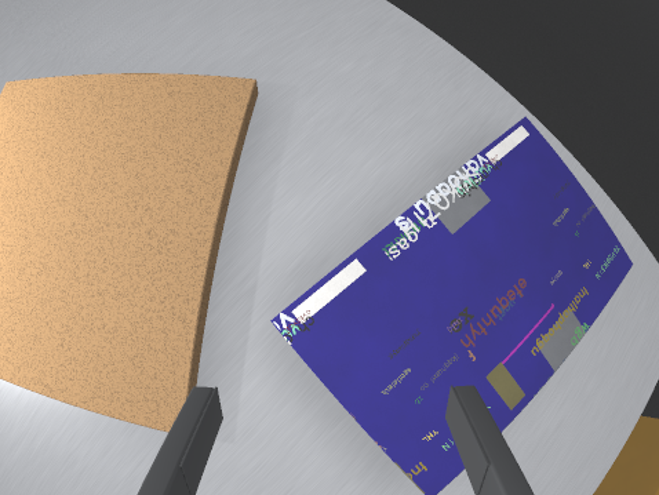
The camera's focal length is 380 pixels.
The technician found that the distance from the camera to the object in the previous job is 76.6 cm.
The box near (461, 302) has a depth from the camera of 21 cm.
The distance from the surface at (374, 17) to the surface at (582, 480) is 44.4 cm.
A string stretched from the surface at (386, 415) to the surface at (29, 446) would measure 26.9 cm.
